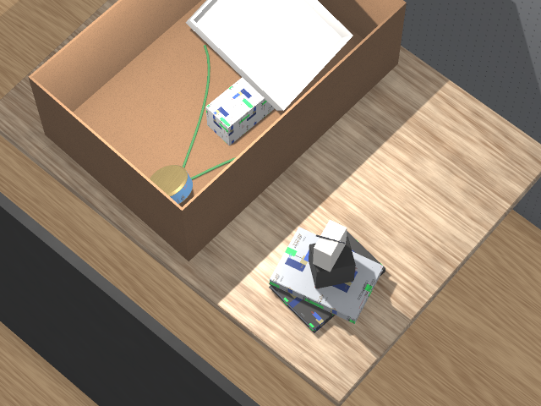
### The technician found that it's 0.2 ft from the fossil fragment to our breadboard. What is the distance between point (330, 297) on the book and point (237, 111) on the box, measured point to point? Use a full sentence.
Measured in 3D, the distance from point (330, 297) on the book to point (237, 111) on the box is 1.4 ft.

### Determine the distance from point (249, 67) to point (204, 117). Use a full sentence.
In the real scene, point (249, 67) and point (204, 117) are separated by 0.5 ft, point to point.

